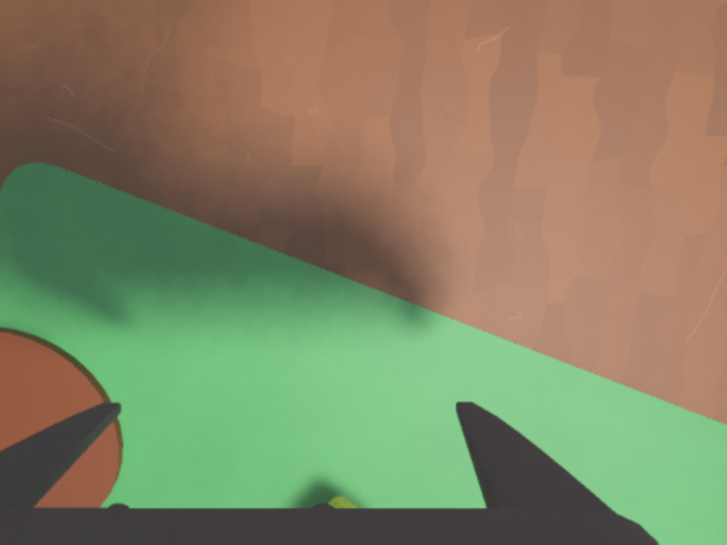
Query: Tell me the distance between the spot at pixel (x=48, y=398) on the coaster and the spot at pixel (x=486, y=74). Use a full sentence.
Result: Measured point to point, the spot at pixel (x=48, y=398) on the coaster and the spot at pixel (x=486, y=74) are 7.6 inches apart.
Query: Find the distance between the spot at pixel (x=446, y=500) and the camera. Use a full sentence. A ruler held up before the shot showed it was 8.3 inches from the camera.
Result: The spot at pixel (x=446, y=500) is at a depth of 8.3 inches.
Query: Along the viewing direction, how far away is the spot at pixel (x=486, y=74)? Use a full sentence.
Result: Along the camera's viewing axis, the spot at pixel (x=486, y=74) is 6.8 inches out.
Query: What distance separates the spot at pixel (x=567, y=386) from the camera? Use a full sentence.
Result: The camera sees the spot at pixel (x=567, y=386) at a depth of 7.8 inches.
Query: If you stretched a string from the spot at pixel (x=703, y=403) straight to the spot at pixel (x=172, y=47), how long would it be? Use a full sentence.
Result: Between the spot at pixel (x=703, y=403) and the spot at pixel (x=172, y=47), the distance is 8.9 inches.
